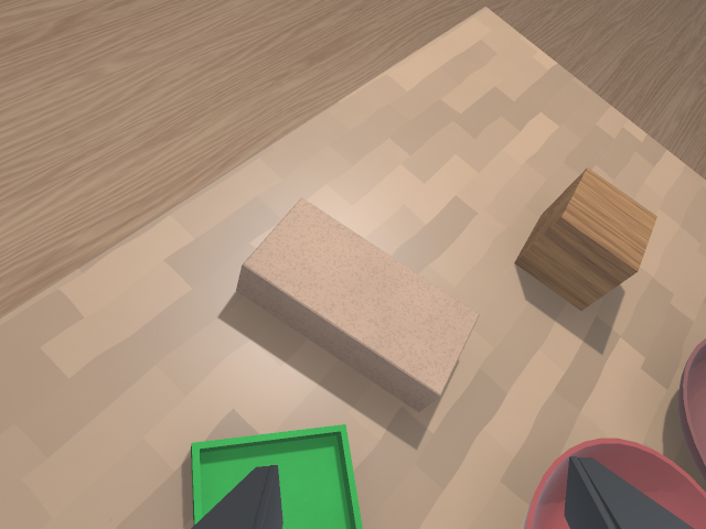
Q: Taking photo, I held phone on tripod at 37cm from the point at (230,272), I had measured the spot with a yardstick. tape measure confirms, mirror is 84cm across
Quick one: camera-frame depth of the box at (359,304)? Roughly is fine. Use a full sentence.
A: The box at (359,304) is at a depth of 34cm.
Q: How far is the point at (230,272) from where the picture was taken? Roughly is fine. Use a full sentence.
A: The point at (230,272) has a depth from the camera of 37cm.
